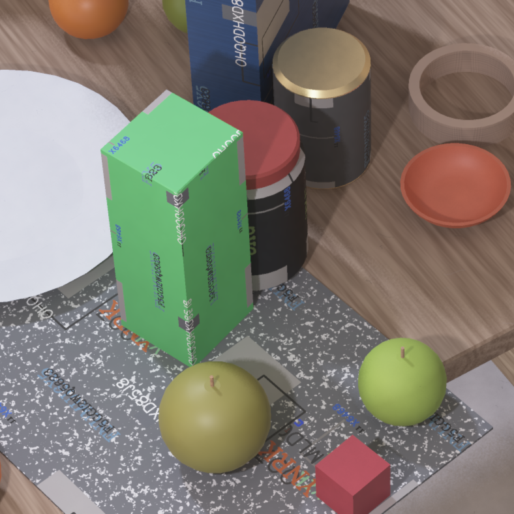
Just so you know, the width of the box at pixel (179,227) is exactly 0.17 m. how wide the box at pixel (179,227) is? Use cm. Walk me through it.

Actual size = 17.0 cm, as given
So the width is 17.0 cm.
